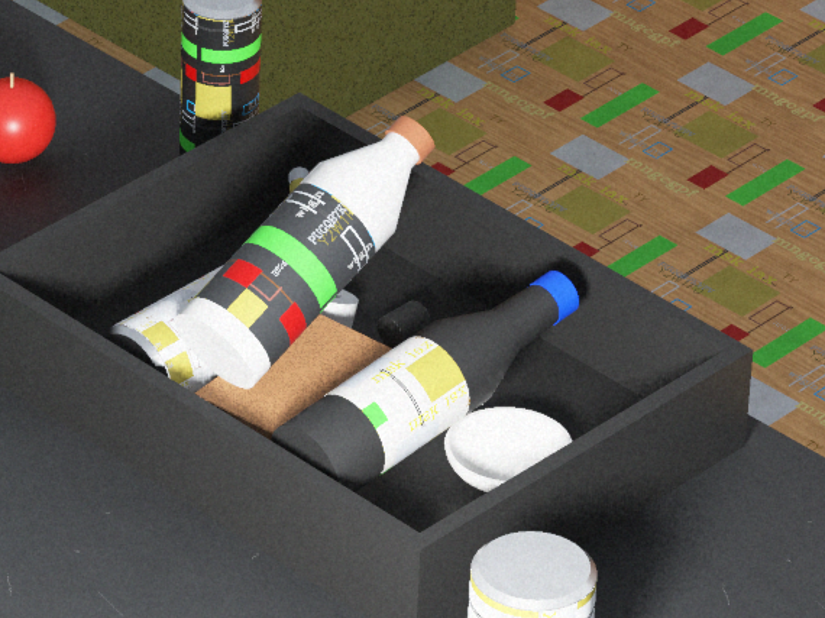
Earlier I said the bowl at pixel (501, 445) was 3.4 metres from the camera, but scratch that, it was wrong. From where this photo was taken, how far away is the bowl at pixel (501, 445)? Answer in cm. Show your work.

Physical size: about 4.5 cm
Endpoints: (486, 410), (522, 469)
Size in the image = sqrt((522 - 486)^2 + (469 - 410)^2) = 69 px
Focal length: about 6050 px
Depth = focal length * physical size / size in the image = 6050 * 4.5 / 69 = 394.6 cm
